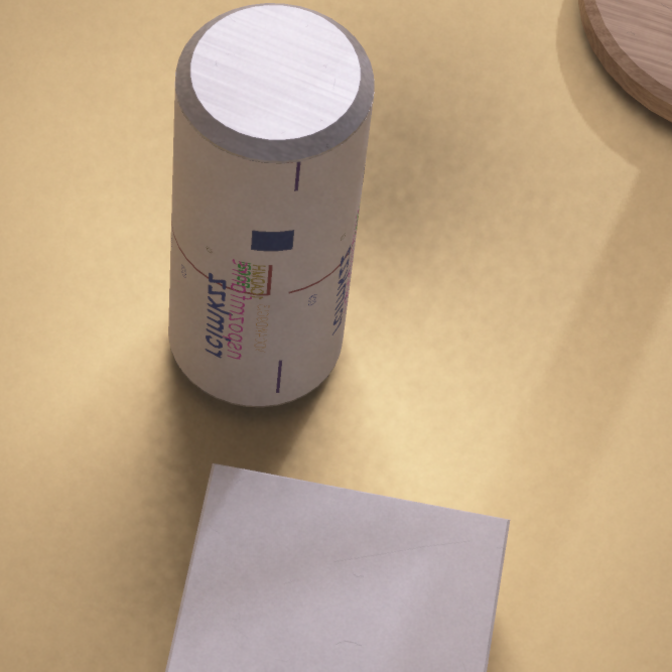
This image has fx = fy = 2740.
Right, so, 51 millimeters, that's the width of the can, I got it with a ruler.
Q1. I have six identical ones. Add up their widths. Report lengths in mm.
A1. Going by the figure you gave, it's 306 millimeters.

